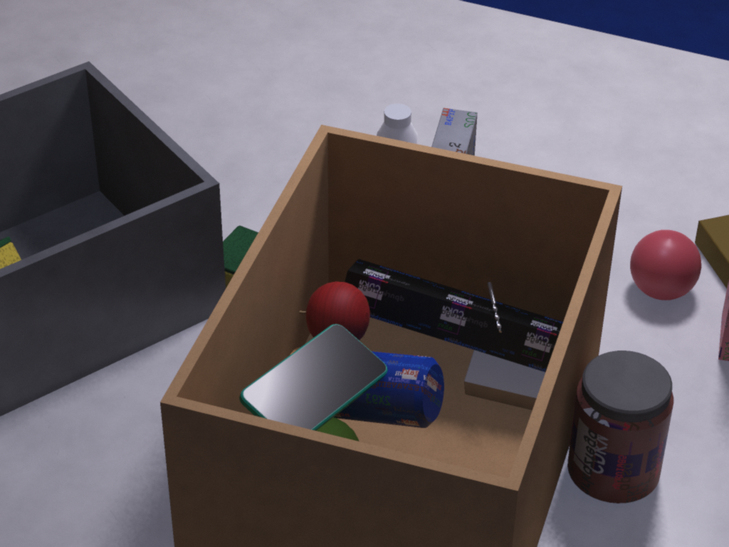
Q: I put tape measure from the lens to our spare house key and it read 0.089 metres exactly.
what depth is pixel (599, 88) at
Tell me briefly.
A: The camera is separated from pixel (599, 88) by 2.11 metres.
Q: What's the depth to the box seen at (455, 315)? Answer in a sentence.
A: Along the camera's viewing axis, the box seen at (455, 315) is 1.65 metres out.
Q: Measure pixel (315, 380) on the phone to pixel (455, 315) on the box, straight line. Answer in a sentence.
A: The Euclidean distance from pixel (315, 380) on the phone to pixel (455, 315) on the box measures 0.2 metres.
